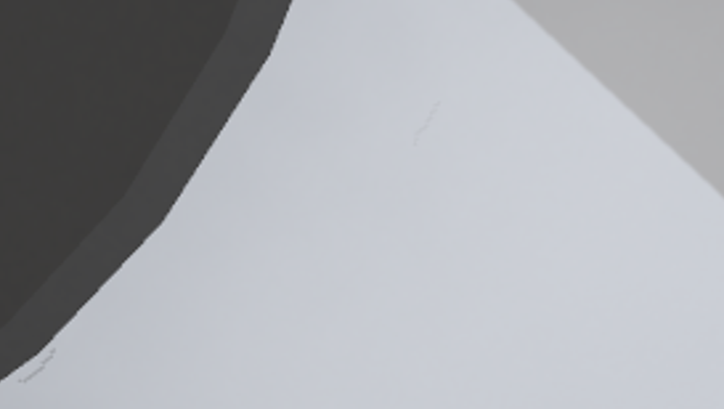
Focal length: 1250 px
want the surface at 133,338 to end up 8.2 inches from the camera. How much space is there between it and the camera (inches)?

4.2 inches

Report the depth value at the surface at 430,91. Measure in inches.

3.9 inches

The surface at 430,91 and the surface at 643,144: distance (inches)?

0.7 inches

